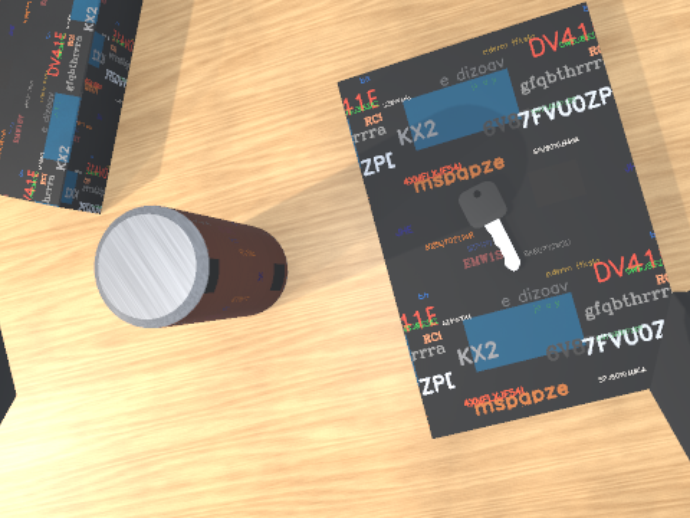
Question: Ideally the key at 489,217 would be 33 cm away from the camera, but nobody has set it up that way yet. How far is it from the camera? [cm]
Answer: It's 42.6 centimeters away.

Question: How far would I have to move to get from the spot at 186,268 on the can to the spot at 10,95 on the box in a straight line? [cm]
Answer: Straight line: 19.4 centimeters.

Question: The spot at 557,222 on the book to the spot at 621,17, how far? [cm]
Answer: About 11.8 centimeters.

